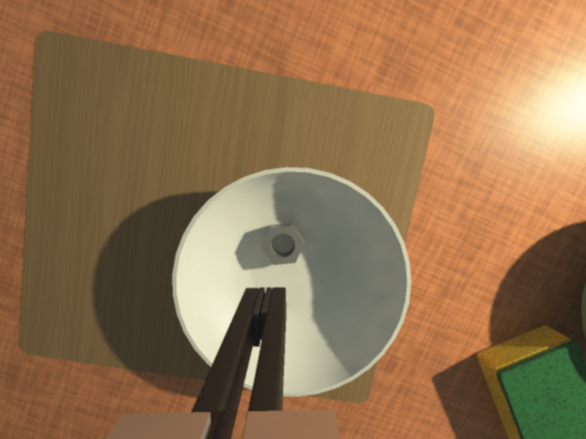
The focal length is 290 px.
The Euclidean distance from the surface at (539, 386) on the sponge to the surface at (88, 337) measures 41 cm.
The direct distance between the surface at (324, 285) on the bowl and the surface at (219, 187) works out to 13 cm.
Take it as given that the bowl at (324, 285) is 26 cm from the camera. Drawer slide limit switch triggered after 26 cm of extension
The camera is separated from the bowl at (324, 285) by 26 cm.
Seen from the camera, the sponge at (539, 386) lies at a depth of 25 cm.
